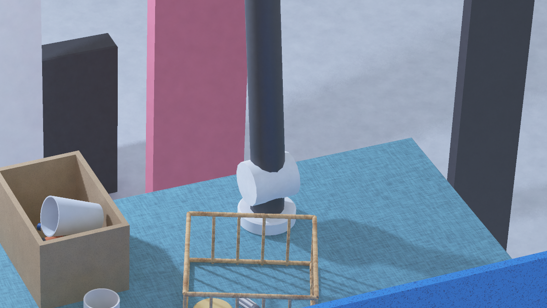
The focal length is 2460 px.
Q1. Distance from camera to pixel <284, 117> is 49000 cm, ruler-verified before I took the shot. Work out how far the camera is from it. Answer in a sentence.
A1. About 737 cm, going by the photo. Is 49000 cm a typo?

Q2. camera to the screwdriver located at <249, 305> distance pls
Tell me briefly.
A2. Somewhere near 519 cm.

